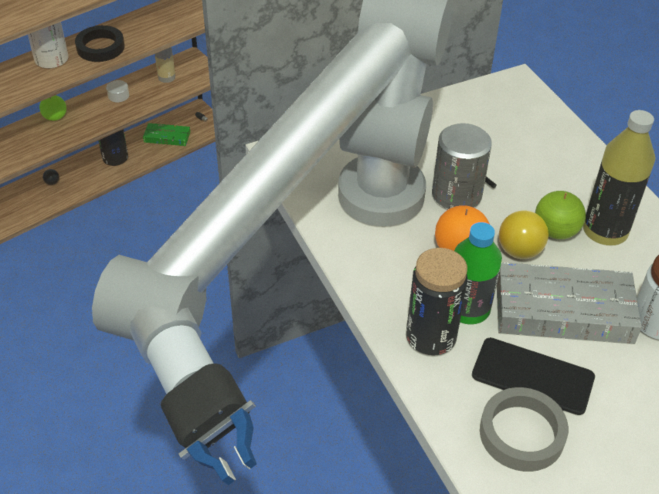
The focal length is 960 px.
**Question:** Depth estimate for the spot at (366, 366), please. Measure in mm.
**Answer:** about 2043 mm

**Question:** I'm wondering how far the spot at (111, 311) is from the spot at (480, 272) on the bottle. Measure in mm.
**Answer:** about 445 mm

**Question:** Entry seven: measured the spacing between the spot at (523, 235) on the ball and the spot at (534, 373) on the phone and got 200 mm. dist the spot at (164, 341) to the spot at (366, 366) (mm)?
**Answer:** about 1017 mm

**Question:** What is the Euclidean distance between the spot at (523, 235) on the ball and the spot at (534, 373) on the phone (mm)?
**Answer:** 200 mm

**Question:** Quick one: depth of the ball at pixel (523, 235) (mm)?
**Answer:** about 1304 mm

